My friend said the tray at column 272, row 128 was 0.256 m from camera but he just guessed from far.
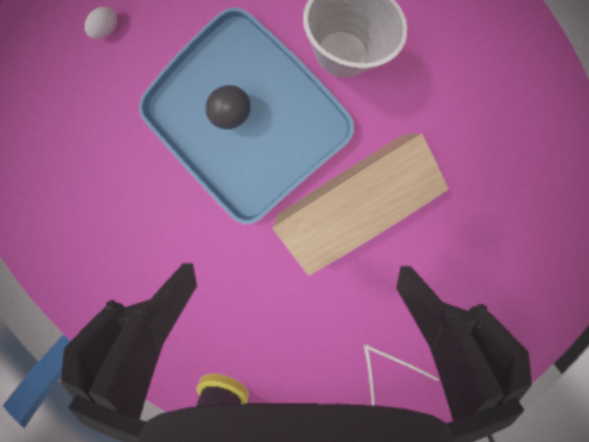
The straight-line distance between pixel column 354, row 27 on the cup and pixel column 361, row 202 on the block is 0.171 m.
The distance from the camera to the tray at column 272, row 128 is 0.247 m.
